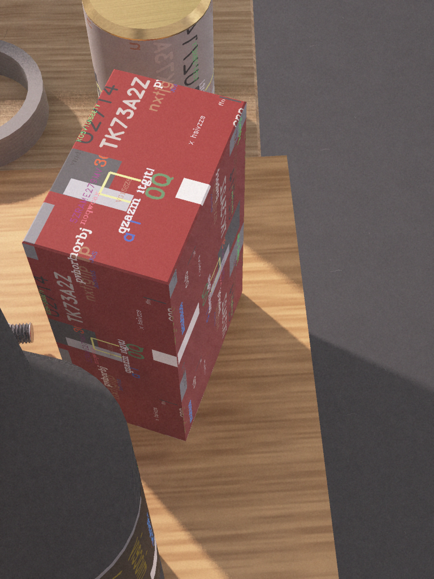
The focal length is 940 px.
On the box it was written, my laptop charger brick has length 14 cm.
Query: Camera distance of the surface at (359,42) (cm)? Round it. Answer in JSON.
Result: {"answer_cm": 184}
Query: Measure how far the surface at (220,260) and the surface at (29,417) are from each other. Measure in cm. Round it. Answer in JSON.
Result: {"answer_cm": 21}
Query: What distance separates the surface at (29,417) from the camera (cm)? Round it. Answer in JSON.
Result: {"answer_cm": 26}
